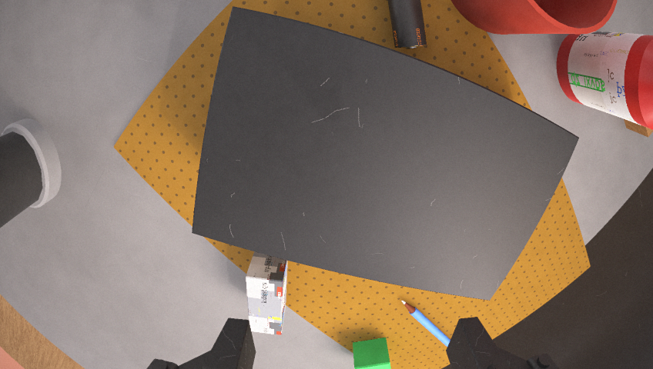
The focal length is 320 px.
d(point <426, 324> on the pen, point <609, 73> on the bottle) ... 0.27 m.
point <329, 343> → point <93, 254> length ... 0.272 m.
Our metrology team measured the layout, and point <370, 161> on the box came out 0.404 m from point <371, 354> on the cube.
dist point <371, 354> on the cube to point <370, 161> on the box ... 0.404 m.
